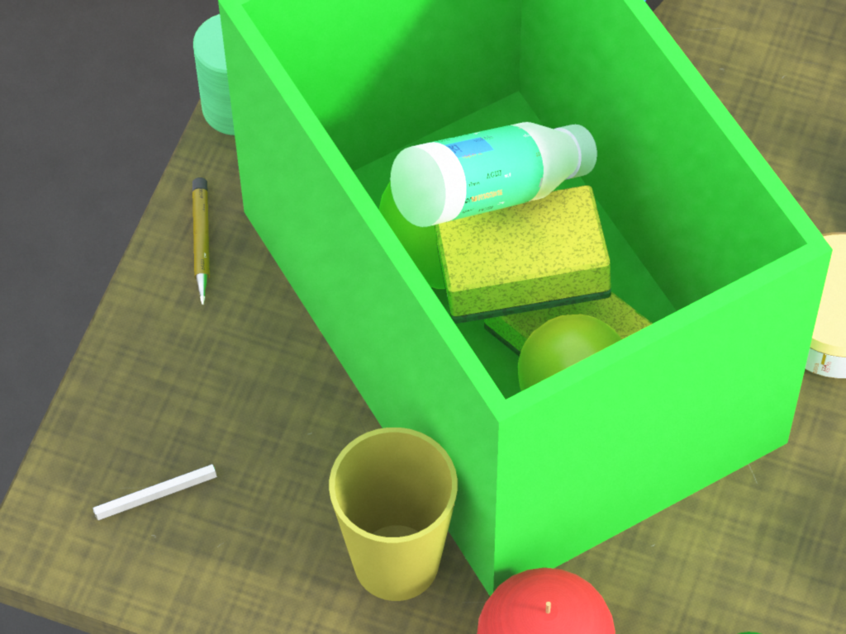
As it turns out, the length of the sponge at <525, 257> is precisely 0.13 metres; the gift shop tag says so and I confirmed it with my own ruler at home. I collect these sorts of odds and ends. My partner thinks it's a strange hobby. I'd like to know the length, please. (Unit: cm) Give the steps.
True span = 13.0 cm (given)
Answer: 13.0 cm
